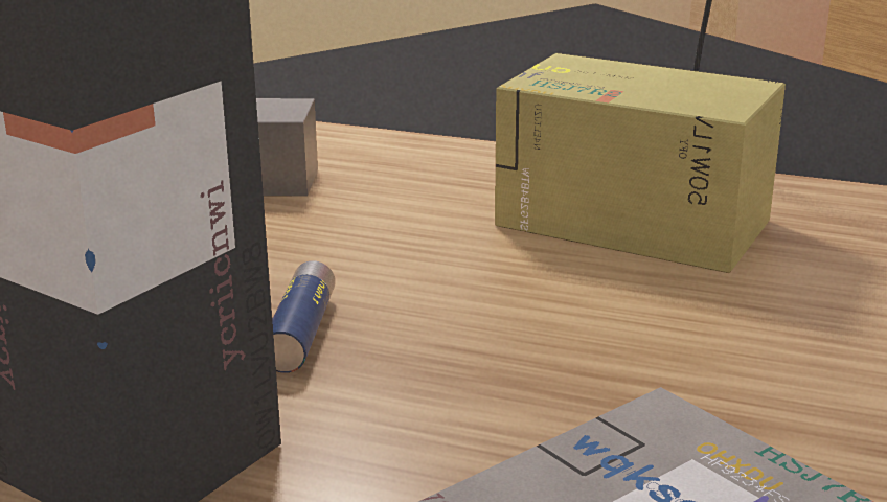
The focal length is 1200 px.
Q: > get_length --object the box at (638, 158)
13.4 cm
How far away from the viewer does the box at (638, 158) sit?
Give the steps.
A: True size ≈ 13.4 cm (your figure)
Edges: (496, 144), (773, 180)
Apparent size = √((773 - 496)² + (180 - 144)²) = 279 px
Distance from the camera = focal length · true size / apparent size = 1200 · 13.4 / 279 = 57.6 cm
